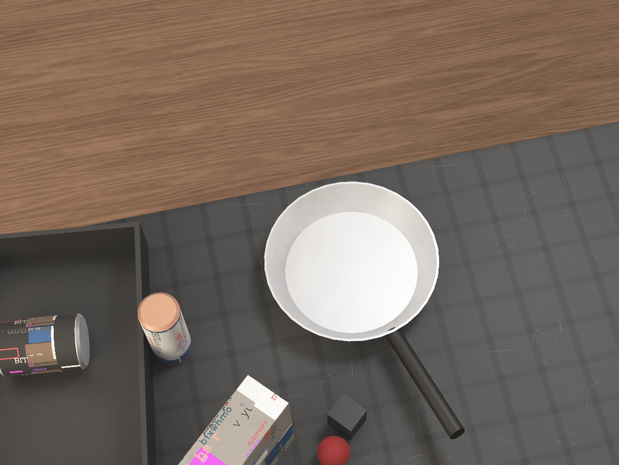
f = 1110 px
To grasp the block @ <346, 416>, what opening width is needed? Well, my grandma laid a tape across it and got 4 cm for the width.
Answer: 4 cm
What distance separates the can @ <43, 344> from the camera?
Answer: Around 129 cm
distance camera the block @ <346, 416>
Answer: Around 129 cm
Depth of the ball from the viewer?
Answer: Around 128 cm
